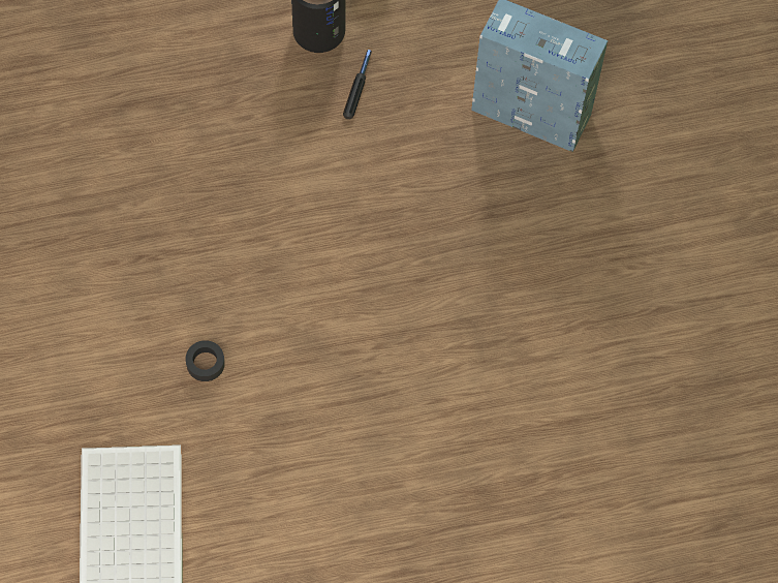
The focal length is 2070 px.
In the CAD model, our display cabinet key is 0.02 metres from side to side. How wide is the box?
0.17 metres or so.

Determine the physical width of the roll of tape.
The roll of tape: about 0.05 metres.

